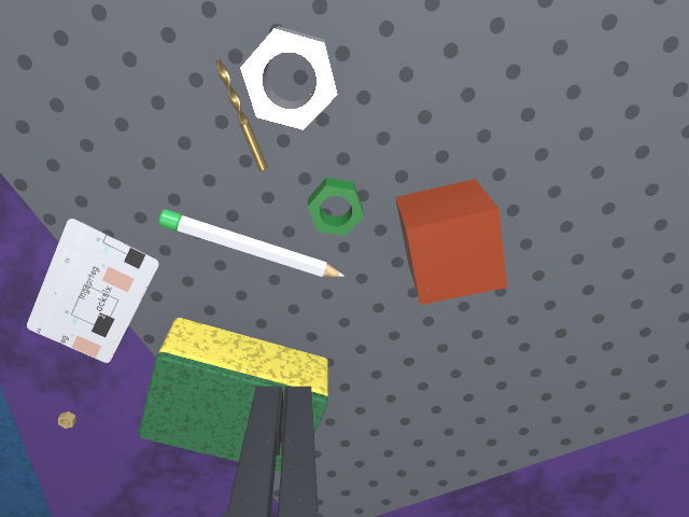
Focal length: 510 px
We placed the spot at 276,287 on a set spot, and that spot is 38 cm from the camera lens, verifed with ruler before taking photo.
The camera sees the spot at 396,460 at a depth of 47 cm.
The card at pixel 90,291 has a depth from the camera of 38 cm.
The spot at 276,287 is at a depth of 38 cm.
